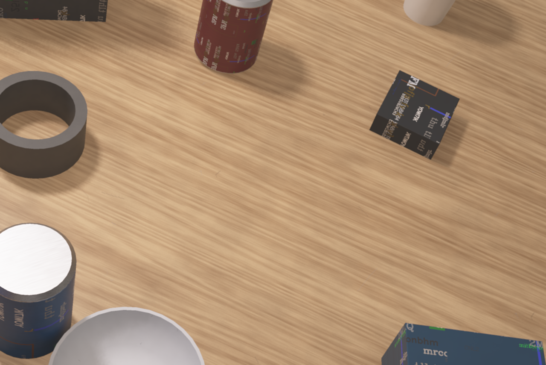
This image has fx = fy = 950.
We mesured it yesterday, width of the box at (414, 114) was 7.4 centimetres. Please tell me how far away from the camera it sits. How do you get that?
Physical size: about 7.4 cm (given)
Edge pixels: (384, 99), (446, 129)
Apparent size = sqrt((446 - 384)^2 + (129 - 99)^2) = 69 px
Distance = focal length * physical size / apparent size = 950 * 7.4 / 69 = 101.9 cm
